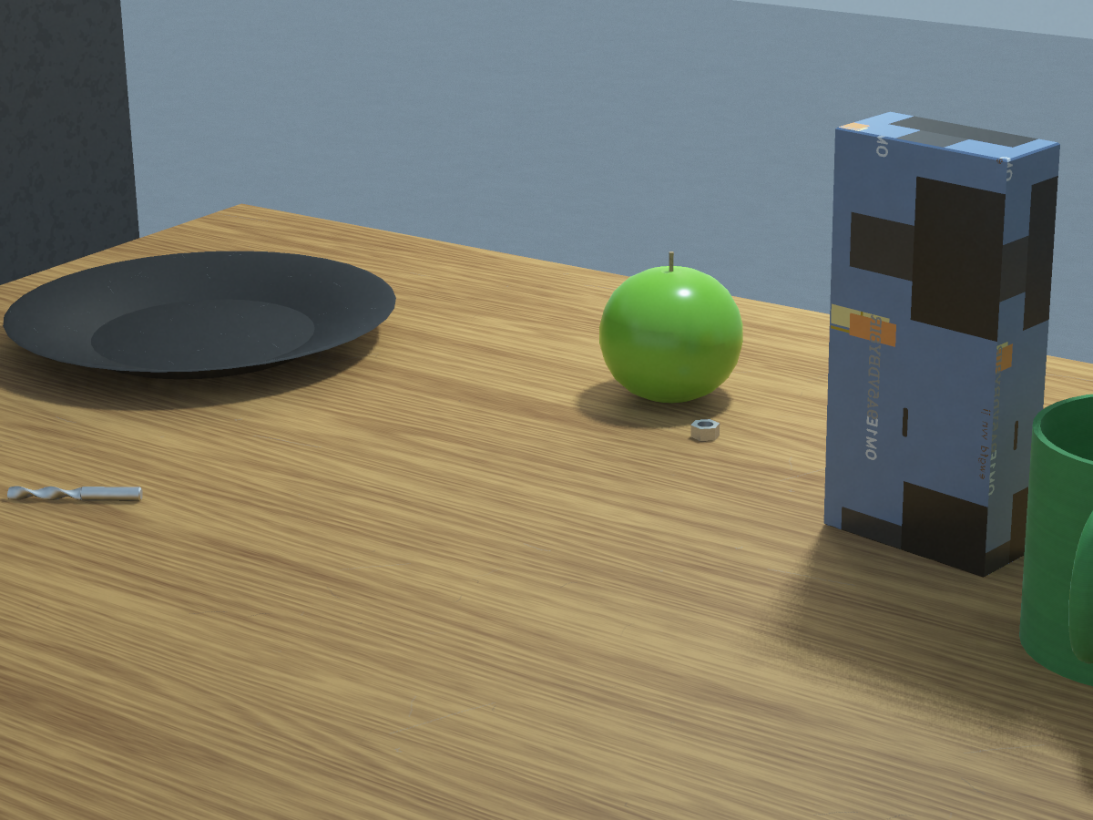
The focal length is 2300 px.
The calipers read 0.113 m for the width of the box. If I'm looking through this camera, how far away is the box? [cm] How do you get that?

Actual size = 11.3 cm, as given
Edges: (829, 337), (1045, 351)
Size in the image = √((1045 - 829)² + (351 - 337)²) = 216 px
Depth = focal length × actual size / size in the image = 2300 × 11.3 / 216 = 120.3 cm
